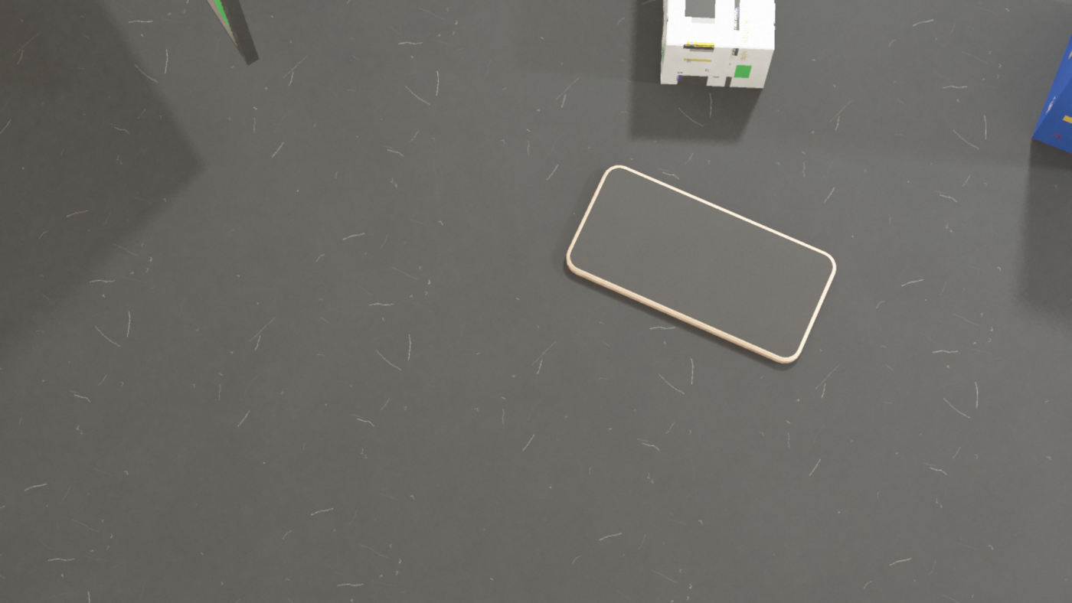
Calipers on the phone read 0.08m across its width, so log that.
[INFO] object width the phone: 0.08m
